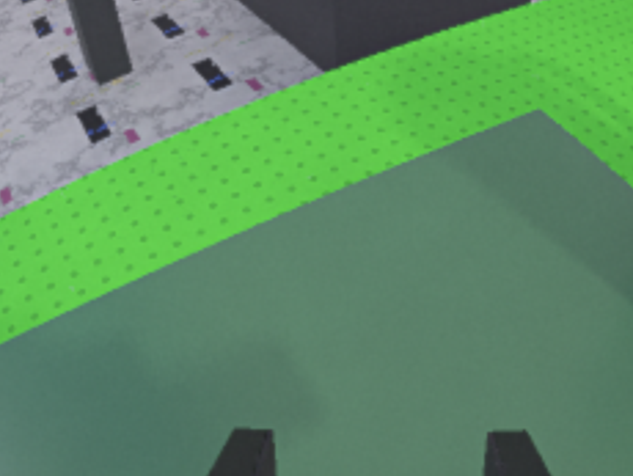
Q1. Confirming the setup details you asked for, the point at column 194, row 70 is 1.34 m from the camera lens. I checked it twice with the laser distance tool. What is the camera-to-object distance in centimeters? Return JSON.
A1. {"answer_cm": 134}

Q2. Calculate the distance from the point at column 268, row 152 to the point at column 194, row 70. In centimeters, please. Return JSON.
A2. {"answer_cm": 116.8}

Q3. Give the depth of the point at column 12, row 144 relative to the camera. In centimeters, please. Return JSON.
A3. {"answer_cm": 122.4}

